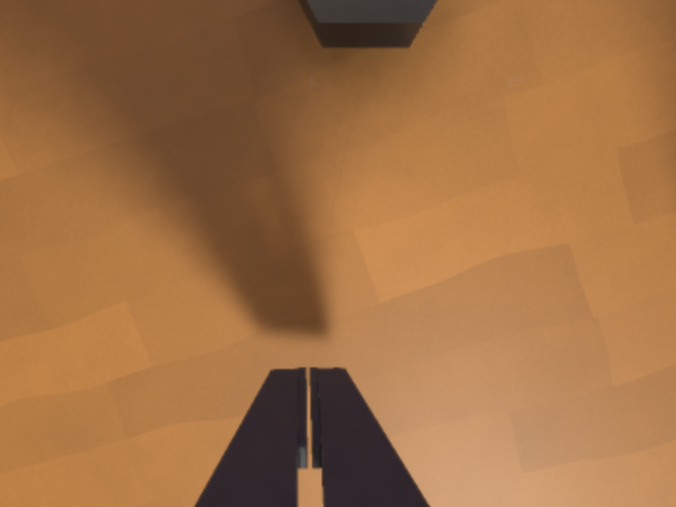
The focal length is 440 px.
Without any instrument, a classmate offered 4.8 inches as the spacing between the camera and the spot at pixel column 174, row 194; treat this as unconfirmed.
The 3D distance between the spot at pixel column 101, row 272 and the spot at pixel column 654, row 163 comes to 5.1 inches.
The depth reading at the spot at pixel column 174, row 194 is 4 inches.
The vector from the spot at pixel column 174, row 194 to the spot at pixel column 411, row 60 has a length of 2.4 inches.
